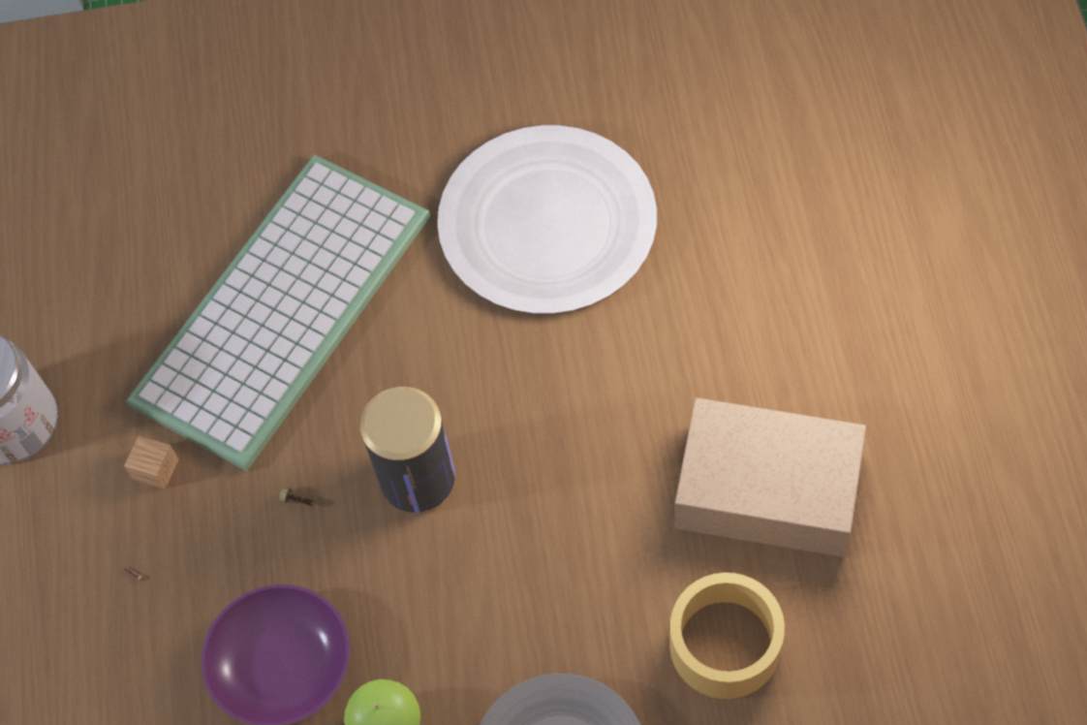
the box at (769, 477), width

0.15m.

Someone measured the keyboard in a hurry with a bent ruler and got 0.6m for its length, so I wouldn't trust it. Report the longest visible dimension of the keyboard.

0.3m.

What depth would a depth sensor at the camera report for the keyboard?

1.62m.

